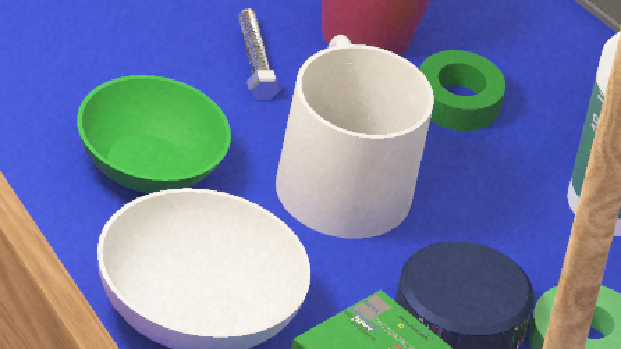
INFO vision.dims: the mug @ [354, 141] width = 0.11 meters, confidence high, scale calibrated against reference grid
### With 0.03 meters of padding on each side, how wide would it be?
That comes to 0.17 meters.

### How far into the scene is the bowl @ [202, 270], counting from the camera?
5.69 meters.

